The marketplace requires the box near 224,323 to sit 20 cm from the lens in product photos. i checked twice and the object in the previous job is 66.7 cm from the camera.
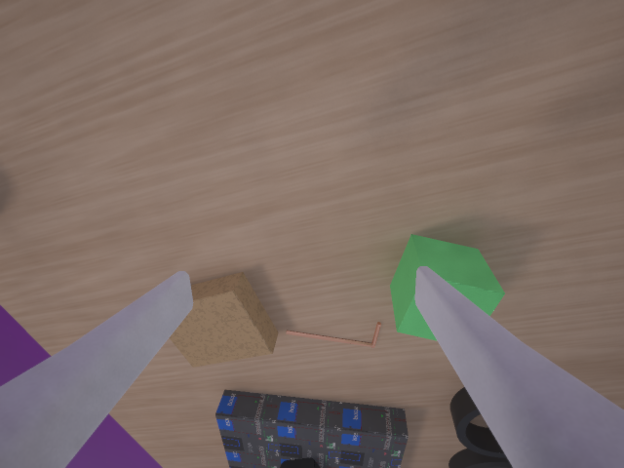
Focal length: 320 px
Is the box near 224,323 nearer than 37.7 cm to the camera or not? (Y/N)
Y
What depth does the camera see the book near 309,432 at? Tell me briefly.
It's 32.6 cm away.
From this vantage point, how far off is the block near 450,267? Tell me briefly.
It's roughly 20.1 cm from the lens.
